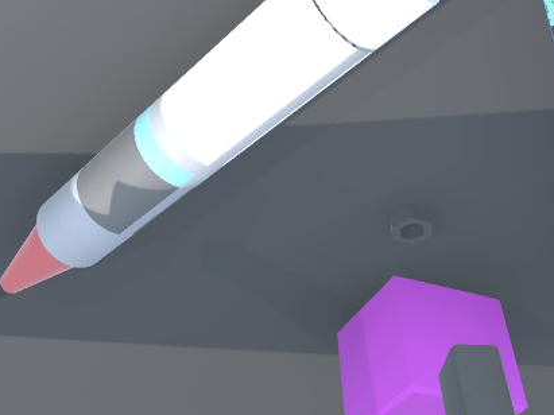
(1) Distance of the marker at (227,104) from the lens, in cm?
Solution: 12.7
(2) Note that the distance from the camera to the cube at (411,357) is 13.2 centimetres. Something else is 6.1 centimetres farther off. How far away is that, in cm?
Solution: 19.3
